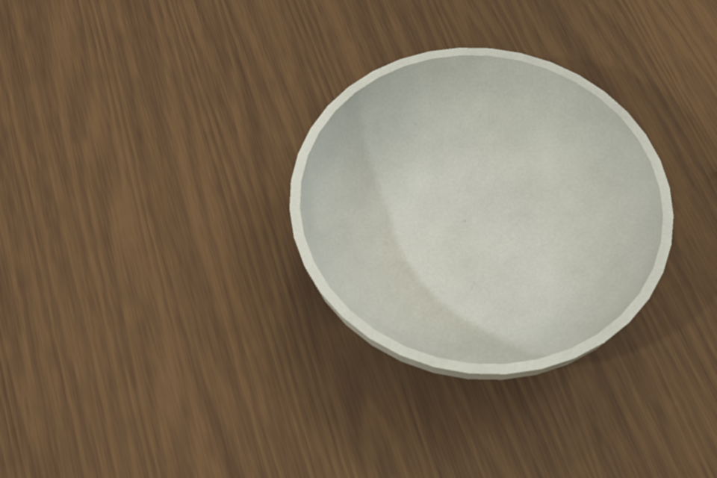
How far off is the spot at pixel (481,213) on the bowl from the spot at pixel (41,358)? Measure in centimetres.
14.6 cm.
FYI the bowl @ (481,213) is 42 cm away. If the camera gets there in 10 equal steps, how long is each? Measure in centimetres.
4.2 cm.
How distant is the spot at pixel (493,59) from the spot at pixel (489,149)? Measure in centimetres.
3.4 cm.
